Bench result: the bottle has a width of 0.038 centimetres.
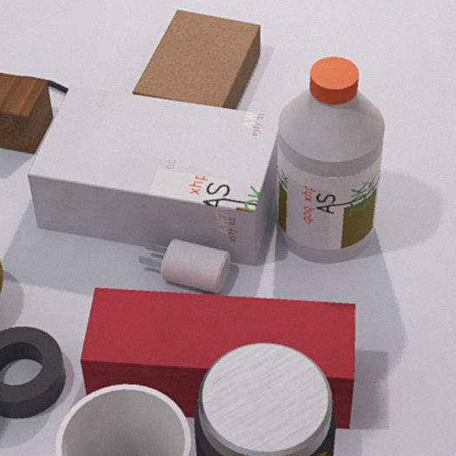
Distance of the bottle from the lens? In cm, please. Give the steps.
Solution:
0.038 centimetres can't be right, so I'll go by the picture.
Physical span: about 6.5 cm
Edges: (278, 157), (381, 163)
Span in pixels = sqrt((381 - 278)^2 + (163 - 157)^2) = 103 px
Focal length: about 1200 px
Depth = focal length * physical span / span in pixels = 1200 * 6.5 / 103 = 75.7 cm
